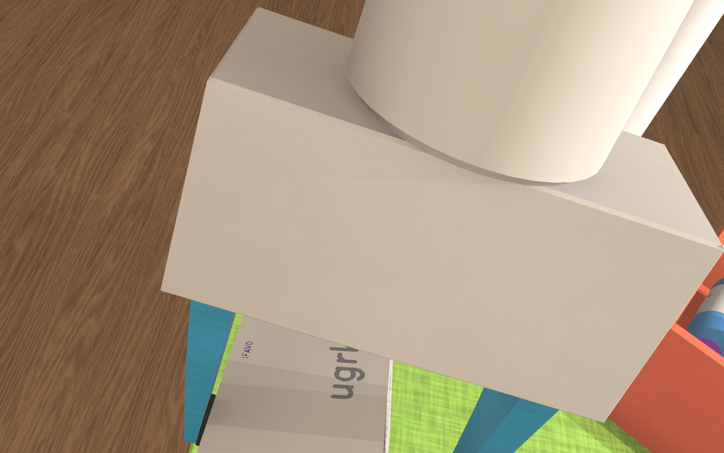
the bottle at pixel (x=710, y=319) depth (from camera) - 29.2 inches
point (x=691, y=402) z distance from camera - 24.5 inches
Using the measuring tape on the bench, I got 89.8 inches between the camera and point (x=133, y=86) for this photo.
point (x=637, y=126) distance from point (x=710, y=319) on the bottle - 11.9 inches
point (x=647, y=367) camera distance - 25 inches
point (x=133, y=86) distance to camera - 89.8 inches
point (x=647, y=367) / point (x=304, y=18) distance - 94.3 inches
